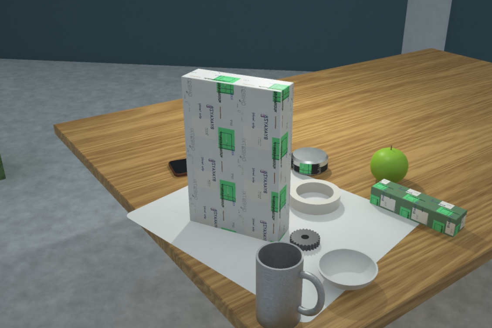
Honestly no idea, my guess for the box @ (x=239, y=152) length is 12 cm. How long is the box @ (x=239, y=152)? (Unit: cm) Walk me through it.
Depth ≈ 88.5 cm
Edge pixels: (232, 231), (237, 74)
Apparent size = √((237 - 232)² + (231 - 74)²) = 157 px
Focal length ≈ 510 px
Actual size = depth × apparent size / focal length = 88.5 × 157 / 510 = 27.2 cm
